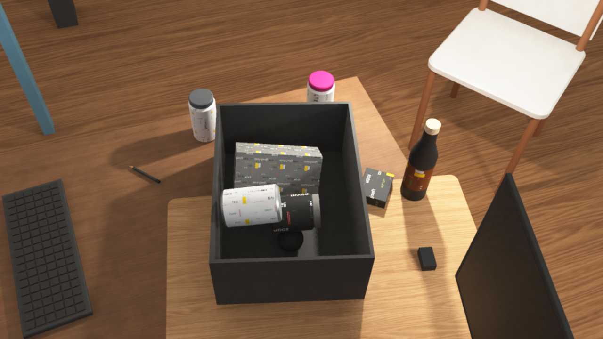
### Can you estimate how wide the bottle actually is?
6 centimetres

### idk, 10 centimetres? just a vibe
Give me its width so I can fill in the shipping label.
6 centimetres

